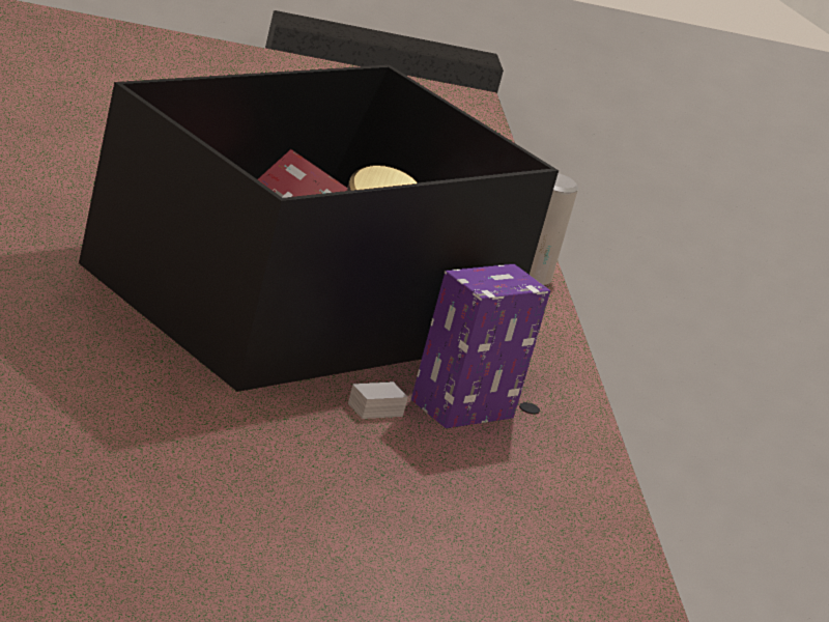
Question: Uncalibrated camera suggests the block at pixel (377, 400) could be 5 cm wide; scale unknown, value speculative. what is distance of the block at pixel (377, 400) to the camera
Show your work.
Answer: Actual size ≈ 3.7 cm
Edge pixels: (377, 382), (379, 417)
Size in pixels = √((379 - 377)² + (417 - 382)²) = 35 px
Focal length ≈ 2370 px
Distance from the camera = focal length × actual size / size in pixels = 2370 × 3.7 / 35 = 250.5 cm
